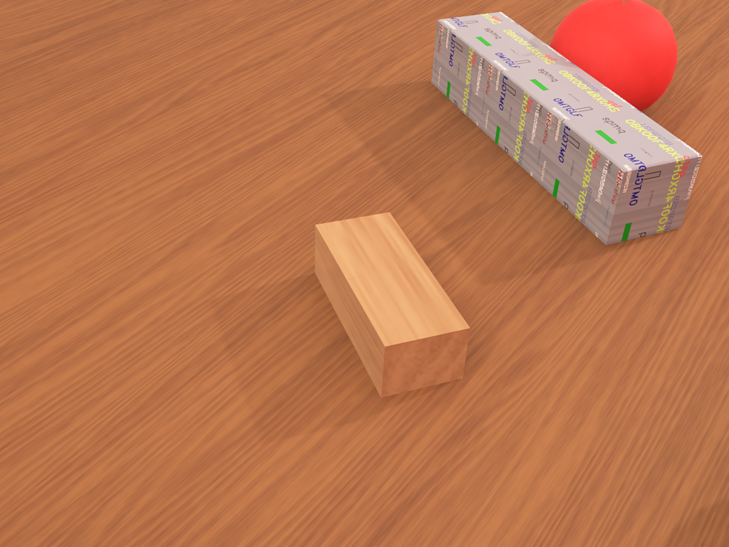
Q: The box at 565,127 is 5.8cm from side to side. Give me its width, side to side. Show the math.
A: Actual size ≈ 5.8 cm (from the question)
So the width is 5.8 cm.
